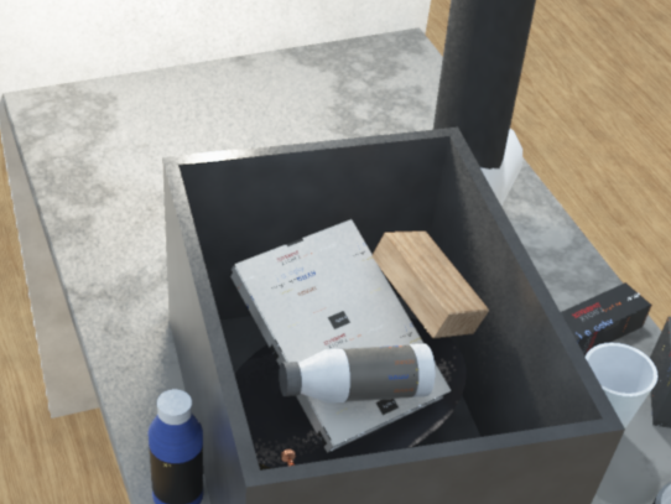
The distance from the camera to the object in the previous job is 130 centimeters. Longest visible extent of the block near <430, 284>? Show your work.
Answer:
Distance from the camera ≈ 101.2 cm
Endpoints: (388, 232), (468, 333)
Span in pixels = √((468 − 388)² + (333 − 232)²) = 129 px
Focal length ≈ 1080 px
Real span = distance from the camera × span in pixels / focal length = 101.2 × 129 / 1080 = 12.1 cm
